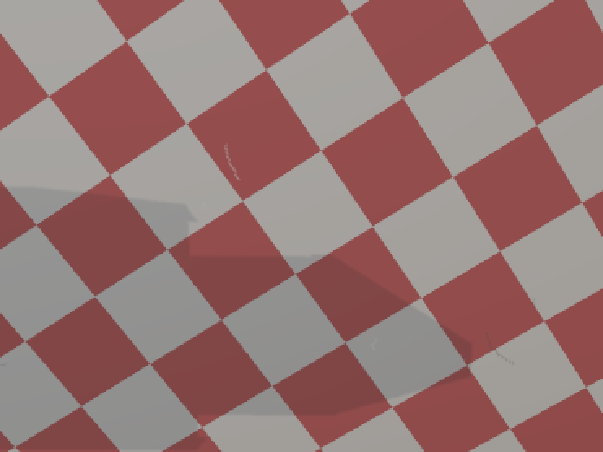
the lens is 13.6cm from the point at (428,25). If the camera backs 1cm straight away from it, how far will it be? 14.6cm
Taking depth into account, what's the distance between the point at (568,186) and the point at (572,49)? about 2.1cm
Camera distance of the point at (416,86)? about 13.9cm
